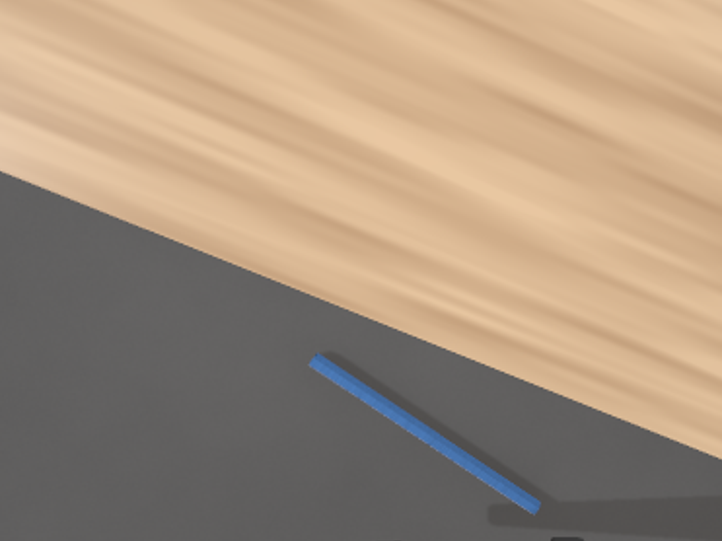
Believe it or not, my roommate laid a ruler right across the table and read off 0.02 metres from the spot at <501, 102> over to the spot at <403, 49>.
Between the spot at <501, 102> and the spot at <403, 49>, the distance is 0.02 metres.
